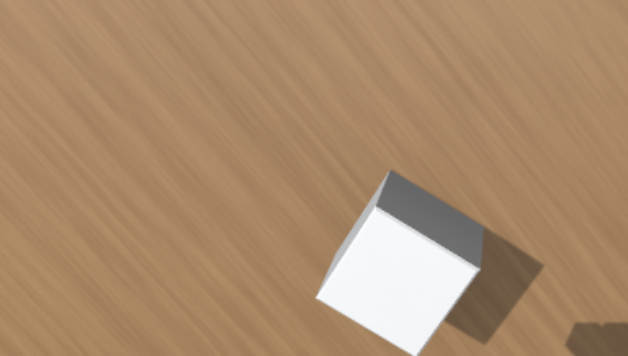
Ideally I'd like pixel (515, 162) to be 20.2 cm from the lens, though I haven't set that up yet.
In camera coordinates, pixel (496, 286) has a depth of 19.9 cm.
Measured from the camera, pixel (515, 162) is 18.9 cm away.
